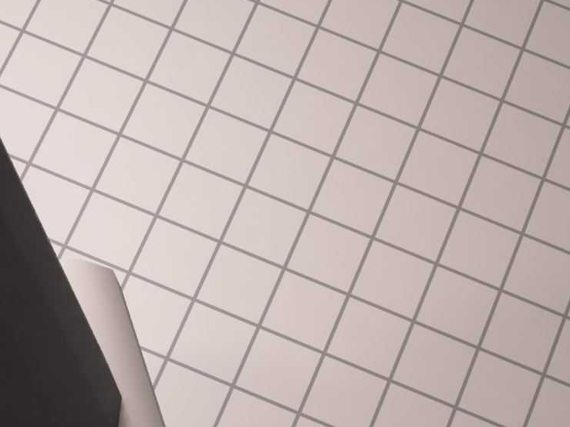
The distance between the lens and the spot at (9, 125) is 46.2 in.
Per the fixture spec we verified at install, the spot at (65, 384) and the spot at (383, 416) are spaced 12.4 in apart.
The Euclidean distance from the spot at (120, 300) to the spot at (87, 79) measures 9.4 in.
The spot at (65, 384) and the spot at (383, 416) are 12.4 in apart.
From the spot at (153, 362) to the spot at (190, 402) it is 1.1 in.
